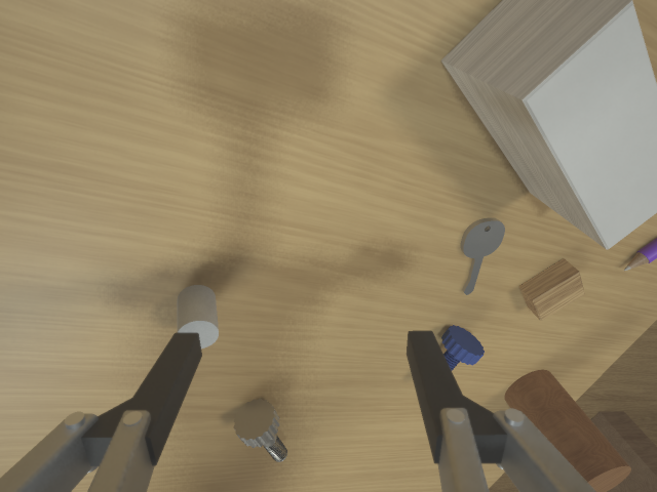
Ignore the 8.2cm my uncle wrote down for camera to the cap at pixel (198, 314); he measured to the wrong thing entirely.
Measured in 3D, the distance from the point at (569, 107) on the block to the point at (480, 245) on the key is 12.2cm.
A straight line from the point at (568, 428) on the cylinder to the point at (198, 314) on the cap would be 30.3cm long.
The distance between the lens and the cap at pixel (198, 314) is 20.9cm.
